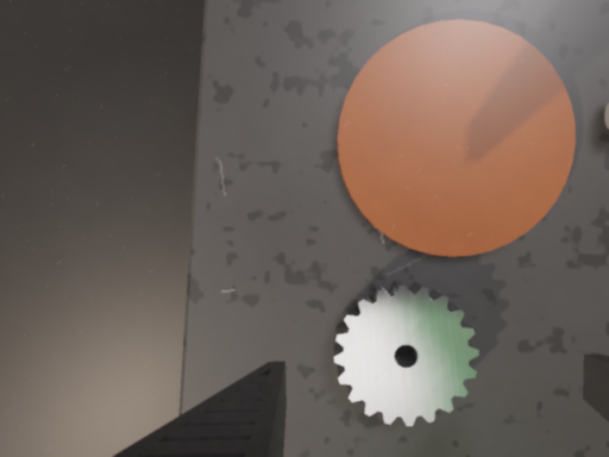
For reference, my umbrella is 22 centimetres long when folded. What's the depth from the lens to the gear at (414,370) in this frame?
16 centimetres.
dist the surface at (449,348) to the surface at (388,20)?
13 centimetres.
